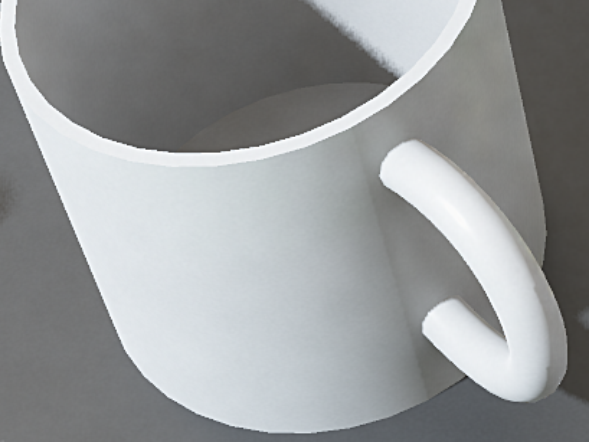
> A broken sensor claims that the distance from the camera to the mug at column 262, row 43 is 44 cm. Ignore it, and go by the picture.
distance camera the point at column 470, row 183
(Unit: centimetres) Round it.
43 cm
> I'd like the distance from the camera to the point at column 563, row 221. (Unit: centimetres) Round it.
51 cm
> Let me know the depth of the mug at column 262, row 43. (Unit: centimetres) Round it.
53 cm
